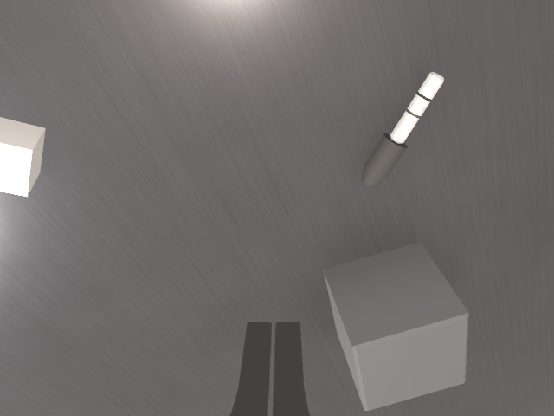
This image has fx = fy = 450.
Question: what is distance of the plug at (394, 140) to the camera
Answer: 18.6 centimeters

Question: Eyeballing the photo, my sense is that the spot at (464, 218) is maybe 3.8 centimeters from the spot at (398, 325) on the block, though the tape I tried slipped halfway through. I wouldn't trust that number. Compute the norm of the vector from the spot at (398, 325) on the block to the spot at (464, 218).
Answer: 7 centimeters

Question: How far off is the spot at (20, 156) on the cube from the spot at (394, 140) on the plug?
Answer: 13.8 centimeters

